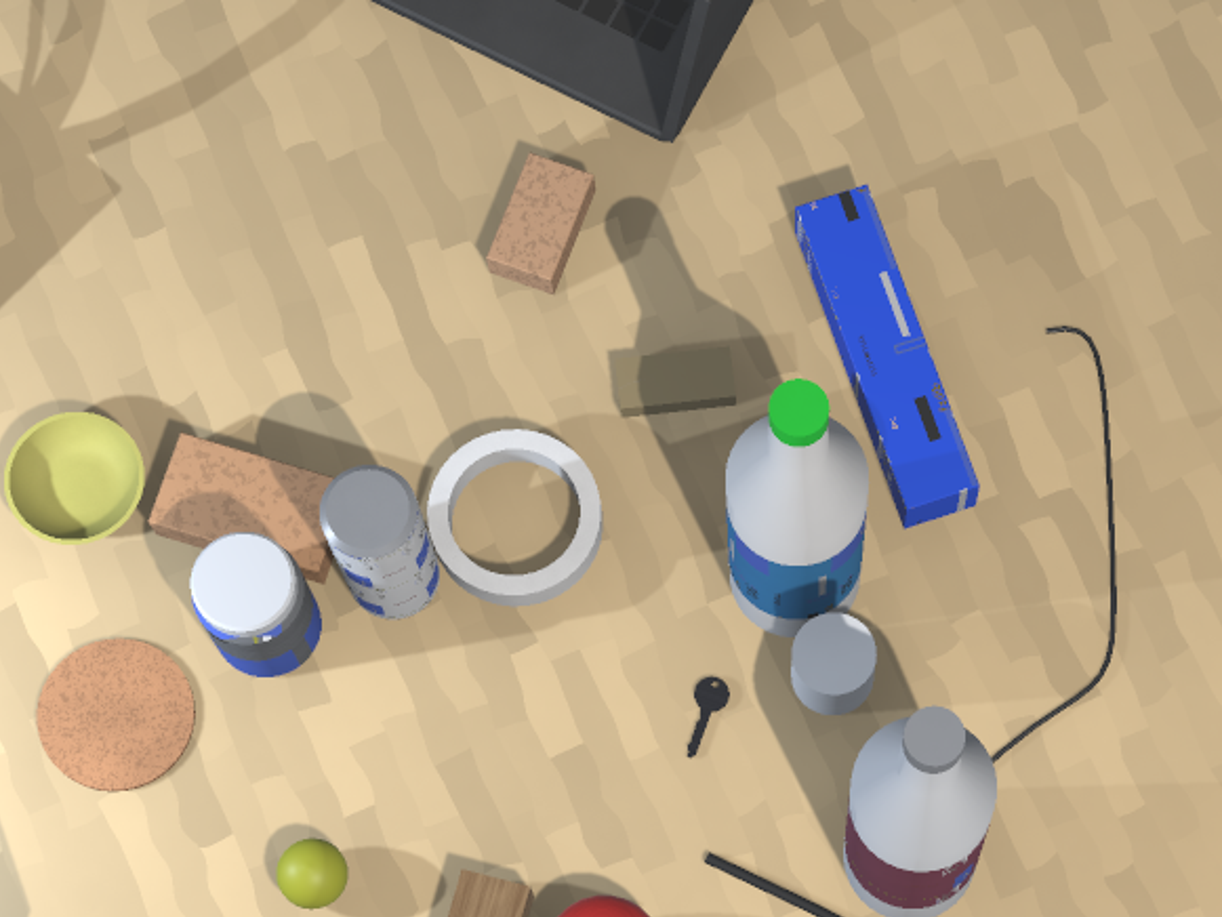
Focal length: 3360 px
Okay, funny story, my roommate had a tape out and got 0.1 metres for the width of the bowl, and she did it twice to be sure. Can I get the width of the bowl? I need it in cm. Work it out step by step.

Real span = 10.0 cm (from the question)
Answer: 10.0 cm
